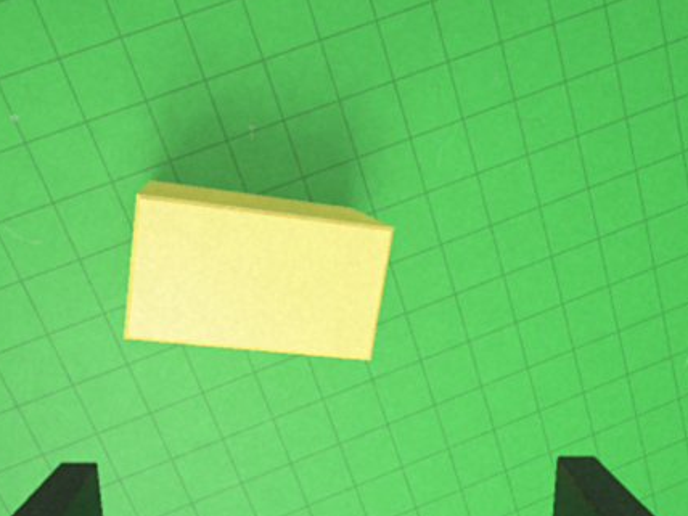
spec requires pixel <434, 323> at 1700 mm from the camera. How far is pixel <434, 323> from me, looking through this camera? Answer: 275 mm
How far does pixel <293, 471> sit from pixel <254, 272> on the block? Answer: 119 mm
